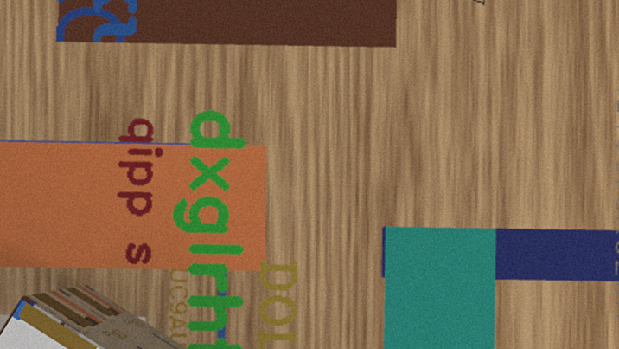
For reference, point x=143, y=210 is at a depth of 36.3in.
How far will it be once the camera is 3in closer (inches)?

33.3in

